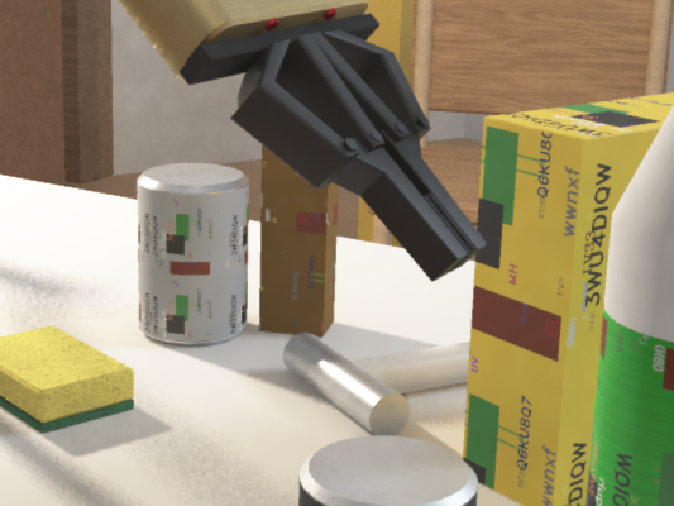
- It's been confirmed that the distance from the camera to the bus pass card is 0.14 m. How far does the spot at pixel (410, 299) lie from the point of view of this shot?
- roughly 1.009 m
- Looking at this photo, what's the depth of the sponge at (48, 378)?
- roughly 0.764 m
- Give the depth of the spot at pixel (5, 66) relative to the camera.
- roughly 3.173 m
